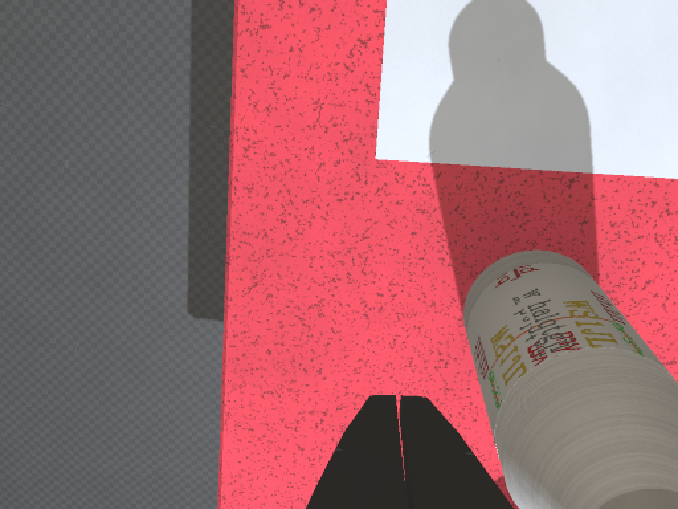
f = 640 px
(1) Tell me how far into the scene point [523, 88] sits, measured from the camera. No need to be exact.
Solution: Looks like 0.23 meters.
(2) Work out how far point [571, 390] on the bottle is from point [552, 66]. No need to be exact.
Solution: ~0.12 meters
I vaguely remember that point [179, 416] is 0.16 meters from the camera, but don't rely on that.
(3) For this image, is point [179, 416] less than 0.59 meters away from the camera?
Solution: no
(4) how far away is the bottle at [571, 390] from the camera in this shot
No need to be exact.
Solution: It's 0.17 meters away.
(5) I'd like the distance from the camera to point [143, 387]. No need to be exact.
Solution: Roughly 1.1 meters.
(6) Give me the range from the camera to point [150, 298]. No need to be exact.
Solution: 1.04 meters.
